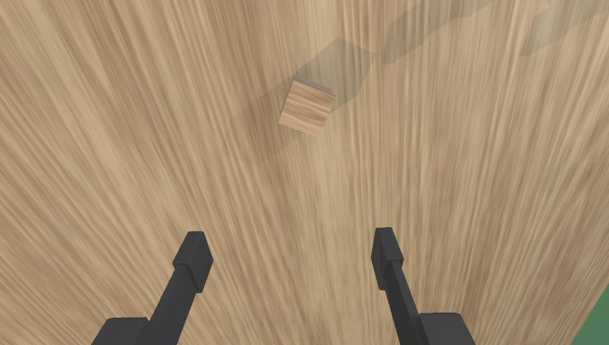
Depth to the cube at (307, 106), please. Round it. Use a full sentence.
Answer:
Seen from the camera, the cube at (307, 106) lies at a depth of 18 centimetres.
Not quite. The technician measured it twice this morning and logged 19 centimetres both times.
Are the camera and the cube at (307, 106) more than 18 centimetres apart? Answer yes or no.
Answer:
Yes
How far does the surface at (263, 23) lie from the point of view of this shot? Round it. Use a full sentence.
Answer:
The depth at the surface at (263, 23) is 19 centimetres.
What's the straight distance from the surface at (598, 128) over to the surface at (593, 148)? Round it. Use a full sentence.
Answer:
The surface at (598, 128) and the surface at (593, 148) are 2 centimetres apart.
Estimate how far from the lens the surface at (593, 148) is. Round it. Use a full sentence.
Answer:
The z-distance from the camera to the surface at (593, 148) is 25 centimetres.
